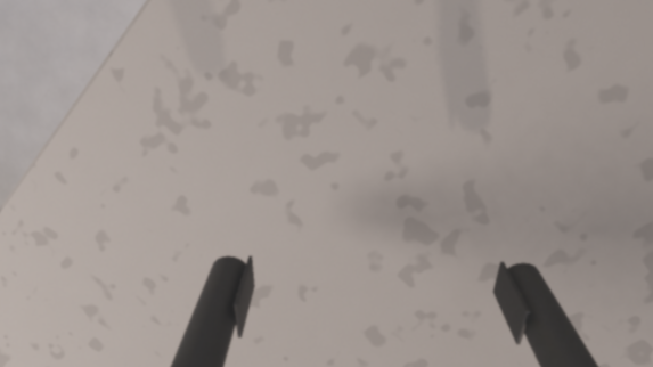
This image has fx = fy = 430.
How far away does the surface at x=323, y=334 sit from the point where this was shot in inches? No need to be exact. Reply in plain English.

I'd say 6 in.

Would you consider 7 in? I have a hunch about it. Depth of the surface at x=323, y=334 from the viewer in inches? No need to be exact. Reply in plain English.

6 in.

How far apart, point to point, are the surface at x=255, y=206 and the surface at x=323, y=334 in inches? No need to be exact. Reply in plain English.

About 2 in apart.

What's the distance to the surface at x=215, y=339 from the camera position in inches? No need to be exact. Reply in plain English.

Looks like 3 in.

